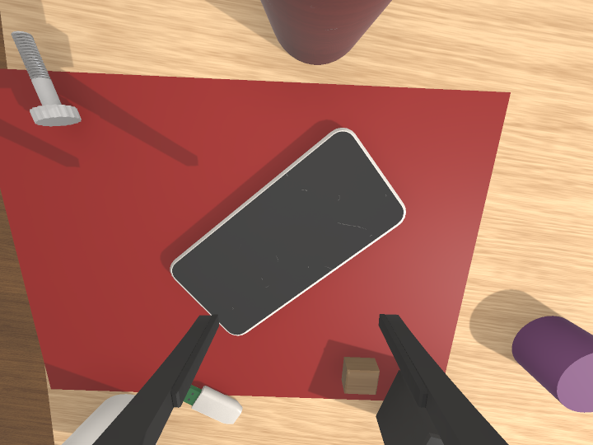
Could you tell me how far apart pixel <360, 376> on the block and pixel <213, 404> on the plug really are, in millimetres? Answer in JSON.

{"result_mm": 109}

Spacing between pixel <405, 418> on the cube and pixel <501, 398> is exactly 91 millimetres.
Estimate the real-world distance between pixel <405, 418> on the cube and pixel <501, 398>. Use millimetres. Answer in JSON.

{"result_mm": 91}

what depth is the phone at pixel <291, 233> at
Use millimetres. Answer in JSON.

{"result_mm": 152}

